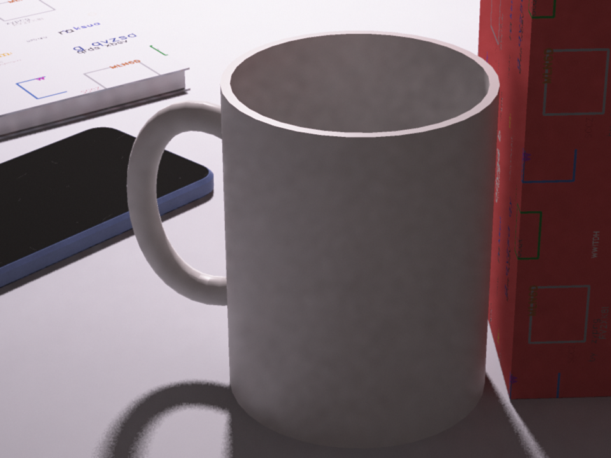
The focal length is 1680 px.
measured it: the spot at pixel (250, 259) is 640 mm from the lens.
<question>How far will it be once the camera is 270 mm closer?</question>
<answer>370 mm</answer>
